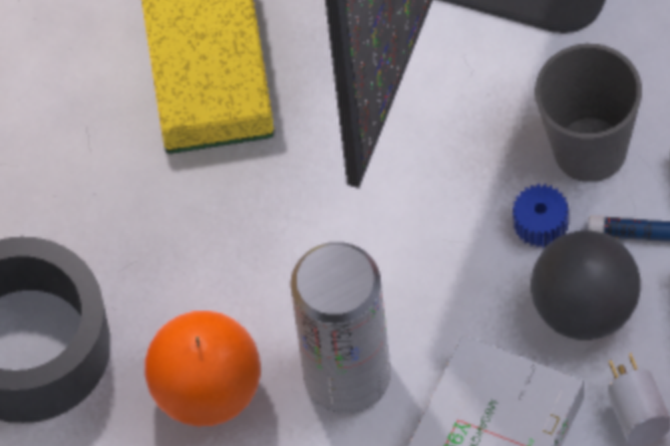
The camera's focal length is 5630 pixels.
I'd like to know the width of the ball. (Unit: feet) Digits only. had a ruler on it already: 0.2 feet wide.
0.2
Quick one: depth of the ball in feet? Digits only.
10.4
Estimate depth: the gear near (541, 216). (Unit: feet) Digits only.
10.6
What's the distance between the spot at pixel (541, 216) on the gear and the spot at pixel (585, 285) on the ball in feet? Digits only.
0.3
